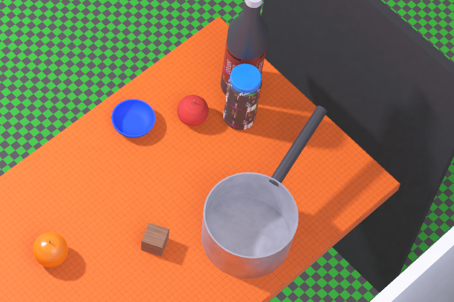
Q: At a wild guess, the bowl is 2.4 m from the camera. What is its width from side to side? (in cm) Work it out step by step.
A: Distance ≈ 259.3 cm
Edges: (118, 103), (148, 132)
Size in the image = √((148 − 118)² + (132 − 103)²) = 42 px
Focal length ≈ 1360 px
Real size = distance × size in the image ÷ focal length = 259.3 × 42 ÷ 1360 = 8.0 cm
